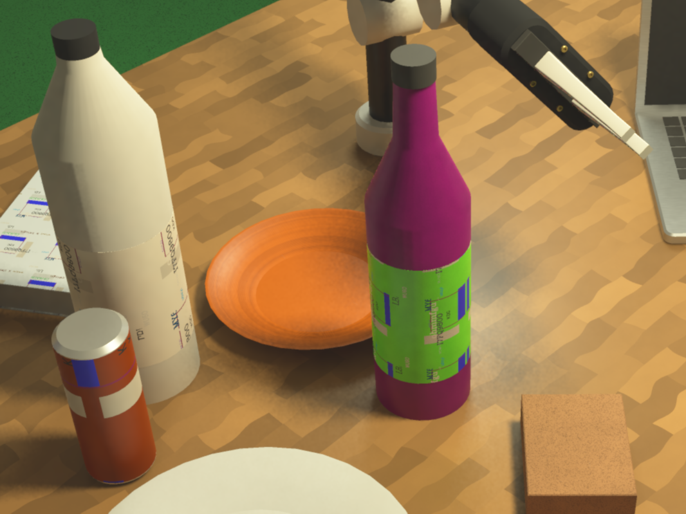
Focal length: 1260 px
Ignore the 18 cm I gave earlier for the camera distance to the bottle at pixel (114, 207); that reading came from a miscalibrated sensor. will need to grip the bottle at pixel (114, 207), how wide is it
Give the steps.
Depth ≈ 91.4 cm
Endpoints: (53, 225), (170, 196)
Span in pixels = √((170 − 53)² + (225 − 196)²) = 121 px
Physical span = depth × span in pixels ÷ focal length = 91.4 × 121 ÷ 1260 = 8.8 cm
